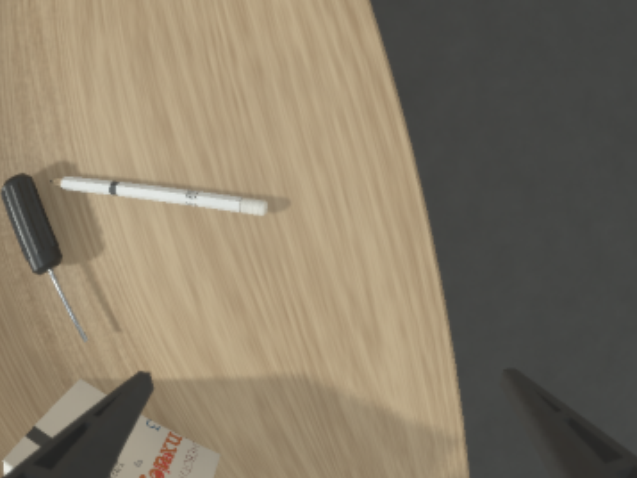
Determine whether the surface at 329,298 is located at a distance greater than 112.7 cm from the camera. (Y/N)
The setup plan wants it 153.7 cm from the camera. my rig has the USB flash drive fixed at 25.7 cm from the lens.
N.
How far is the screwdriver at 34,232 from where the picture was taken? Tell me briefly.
The distance between the lens and the screwdriver at 34,232 is 16.4 cm.
